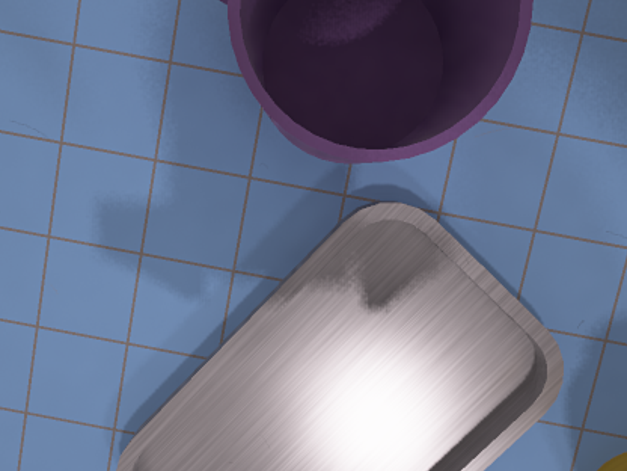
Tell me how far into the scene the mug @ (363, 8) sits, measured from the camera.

221 mm.

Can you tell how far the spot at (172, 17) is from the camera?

224 mm.

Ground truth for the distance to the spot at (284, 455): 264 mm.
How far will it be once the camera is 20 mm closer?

244 mm.

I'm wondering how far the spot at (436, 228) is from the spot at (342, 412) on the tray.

91 mm.

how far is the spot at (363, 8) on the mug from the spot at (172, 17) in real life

79 mm.

